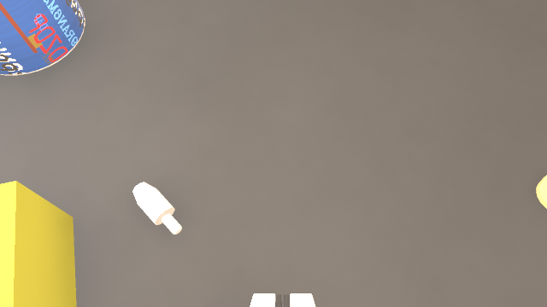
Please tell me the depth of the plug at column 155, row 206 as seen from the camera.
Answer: 7.5 in
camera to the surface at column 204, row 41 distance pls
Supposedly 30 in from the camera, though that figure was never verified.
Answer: 10 in
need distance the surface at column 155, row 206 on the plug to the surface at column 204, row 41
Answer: 4.7 in
